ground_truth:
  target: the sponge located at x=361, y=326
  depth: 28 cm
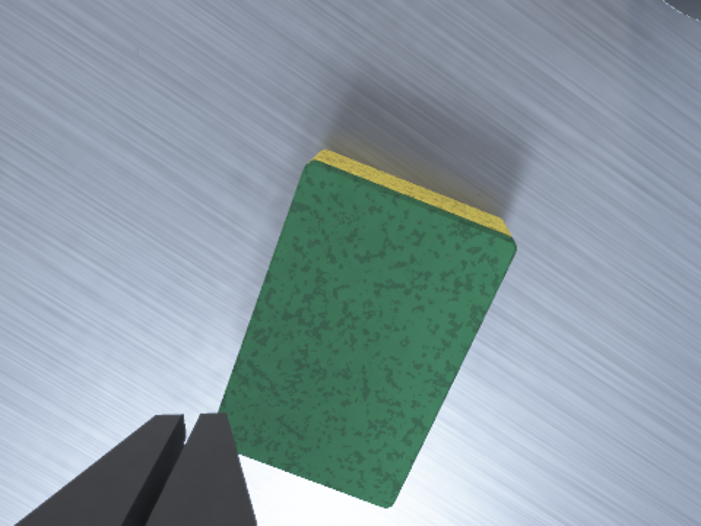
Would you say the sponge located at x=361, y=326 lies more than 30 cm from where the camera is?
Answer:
nope
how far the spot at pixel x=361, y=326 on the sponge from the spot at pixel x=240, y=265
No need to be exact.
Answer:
Straight line: 8 cm.
